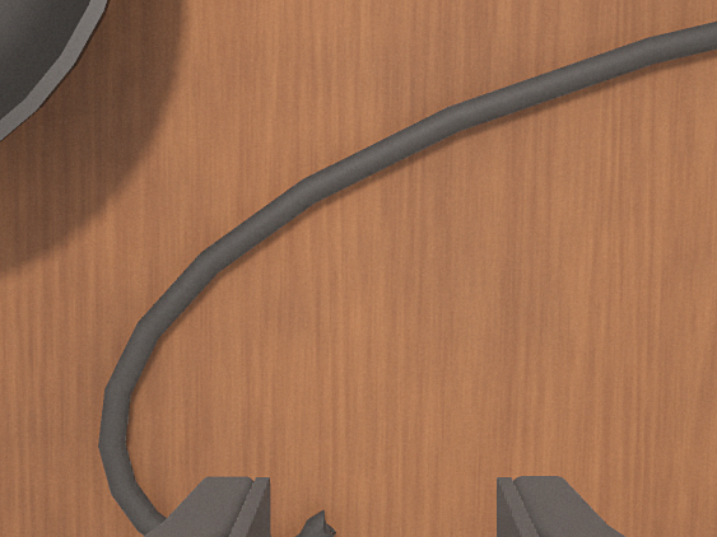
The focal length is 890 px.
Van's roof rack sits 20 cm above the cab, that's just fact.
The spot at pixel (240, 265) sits 22 cm from the camera.
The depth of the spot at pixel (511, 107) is 21 cm.
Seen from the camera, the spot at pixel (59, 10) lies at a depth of 20 cm.
